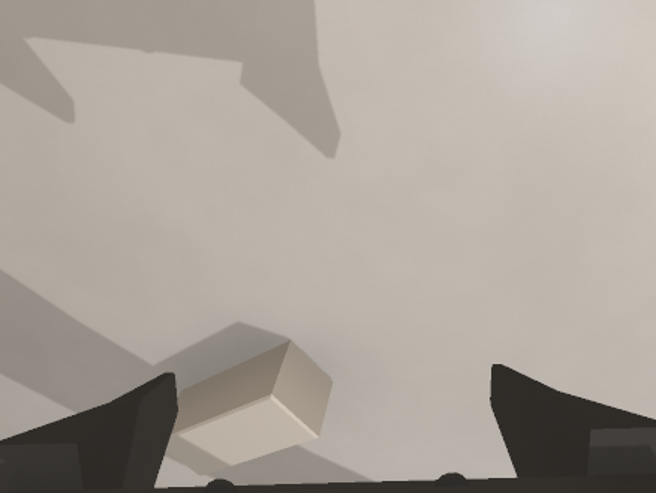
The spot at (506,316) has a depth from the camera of 8.8 inches.
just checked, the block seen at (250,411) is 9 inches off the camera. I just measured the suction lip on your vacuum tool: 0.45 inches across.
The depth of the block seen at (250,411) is 9 inches.
